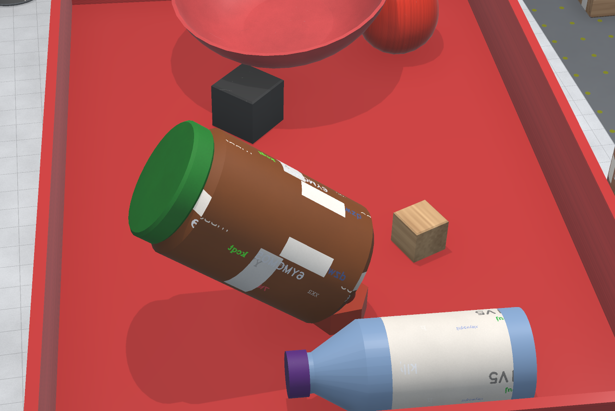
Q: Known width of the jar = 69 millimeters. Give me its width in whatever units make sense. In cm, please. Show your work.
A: Actual size = 6.9 cm, as given
Answer: 6.9 cm
